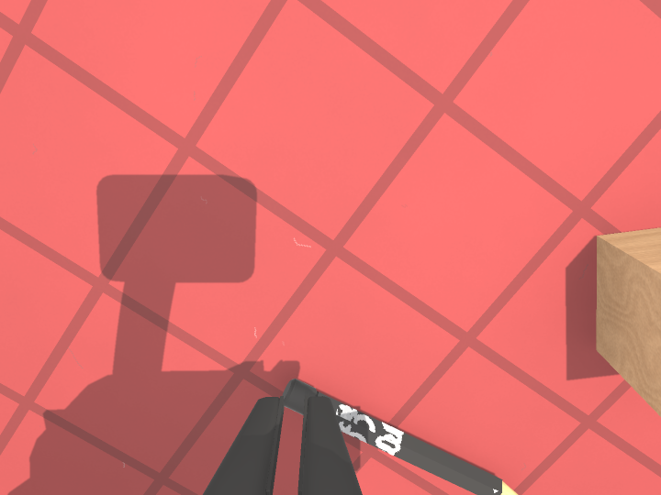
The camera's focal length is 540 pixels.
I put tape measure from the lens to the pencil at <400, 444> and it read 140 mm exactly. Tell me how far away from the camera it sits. 140 mm
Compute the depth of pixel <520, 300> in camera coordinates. roughly 135 mm
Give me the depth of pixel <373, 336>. roughly 138 mm
